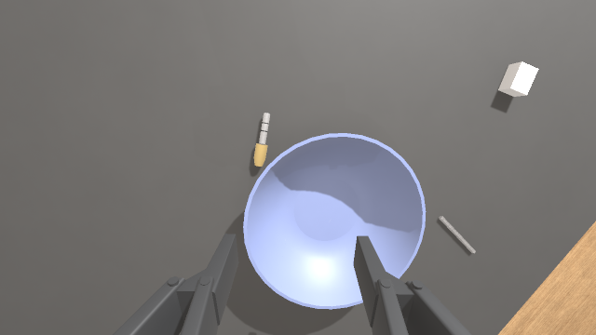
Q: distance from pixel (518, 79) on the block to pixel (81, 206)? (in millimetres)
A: Around 441 mm
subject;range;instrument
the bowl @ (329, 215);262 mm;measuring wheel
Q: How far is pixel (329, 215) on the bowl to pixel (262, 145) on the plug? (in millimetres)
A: Around 101 mm
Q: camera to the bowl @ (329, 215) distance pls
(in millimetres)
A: 262 mm
